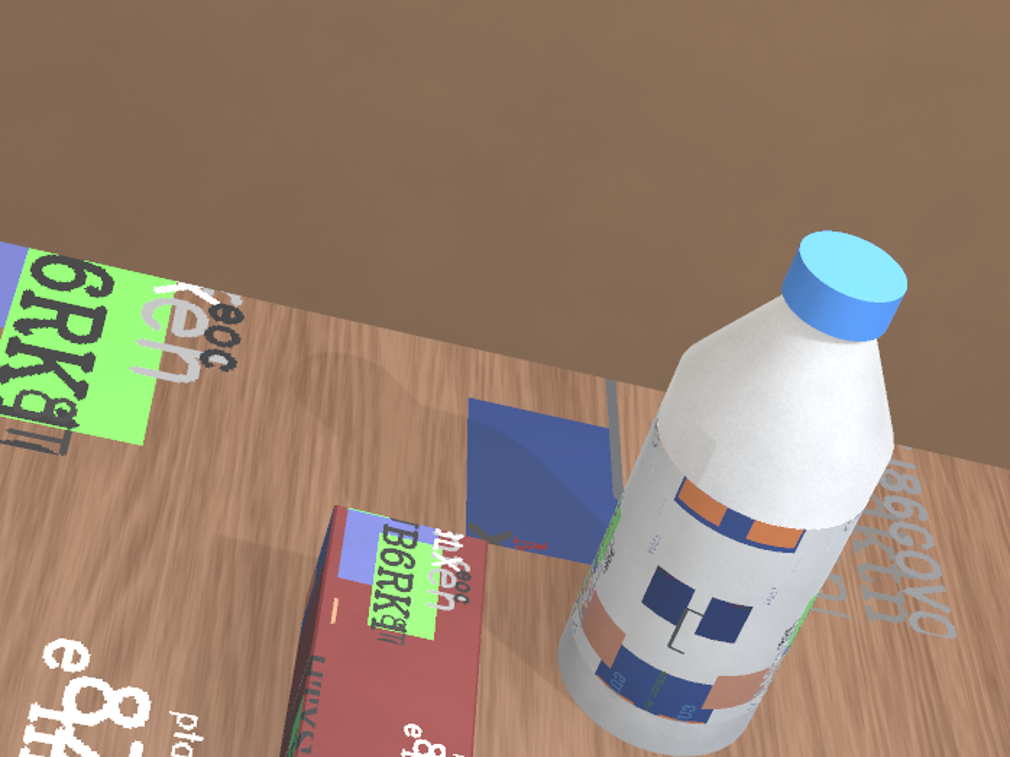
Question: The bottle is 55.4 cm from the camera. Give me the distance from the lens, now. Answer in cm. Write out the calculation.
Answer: Depth ≈ 55.4 cm (given)
Answer: 55.4 cm
